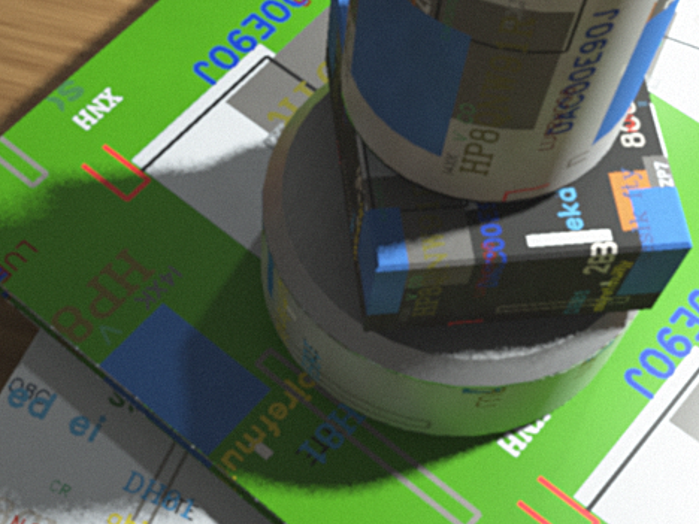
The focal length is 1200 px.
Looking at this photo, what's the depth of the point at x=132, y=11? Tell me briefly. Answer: 35.7 centimeters.
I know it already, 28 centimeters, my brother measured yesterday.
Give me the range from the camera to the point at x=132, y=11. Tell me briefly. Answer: 28 centimeters from the camera.
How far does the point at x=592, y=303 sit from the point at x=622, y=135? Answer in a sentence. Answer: It comes to 2.5 centimeters.
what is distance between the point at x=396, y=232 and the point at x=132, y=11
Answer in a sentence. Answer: I get 13.4 centimeters.
